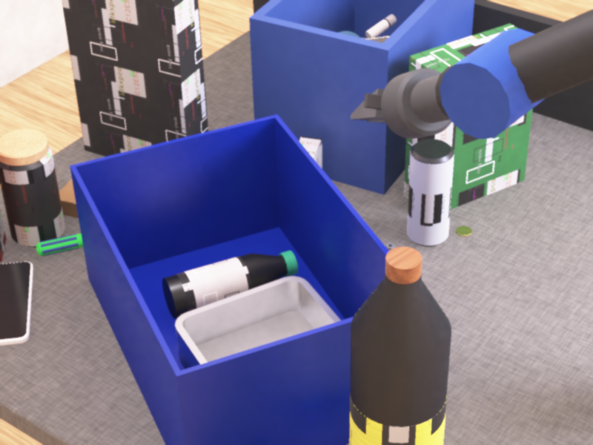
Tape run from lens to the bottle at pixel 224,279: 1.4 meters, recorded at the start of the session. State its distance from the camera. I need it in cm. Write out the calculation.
Depth = 140.0 cm (from the question)
Answer: 140.0 cm
